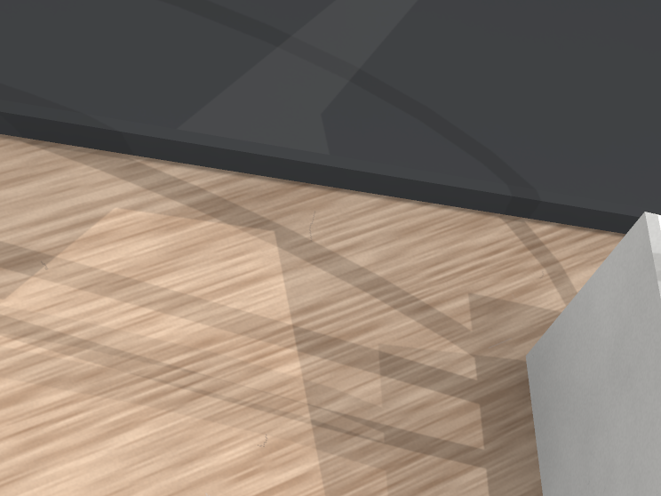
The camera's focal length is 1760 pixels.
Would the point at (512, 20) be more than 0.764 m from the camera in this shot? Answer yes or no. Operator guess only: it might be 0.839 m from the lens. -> No.
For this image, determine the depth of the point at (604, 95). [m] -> 0.506
